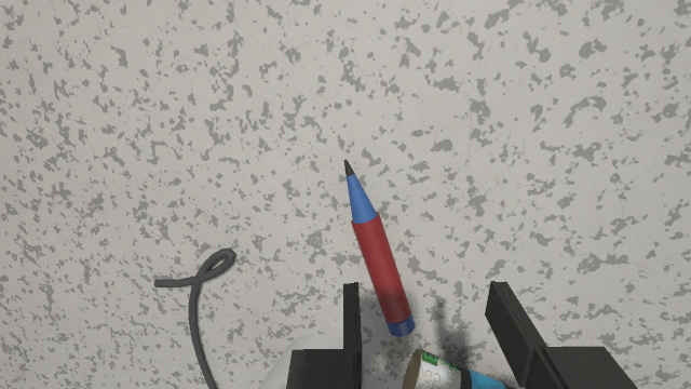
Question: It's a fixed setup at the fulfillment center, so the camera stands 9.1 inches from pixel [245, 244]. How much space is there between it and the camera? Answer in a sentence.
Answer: The distance between the lens and pixel [245, 244] is 9.1 inches.

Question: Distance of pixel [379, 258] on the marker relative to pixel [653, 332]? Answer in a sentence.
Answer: Pixel [379, 258] on the marker and pixel [653, 332] are 5.9 inches apart.

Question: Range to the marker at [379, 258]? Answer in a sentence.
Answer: The camera sees the marker at [379, 258] at a depth of 7.8 inches.

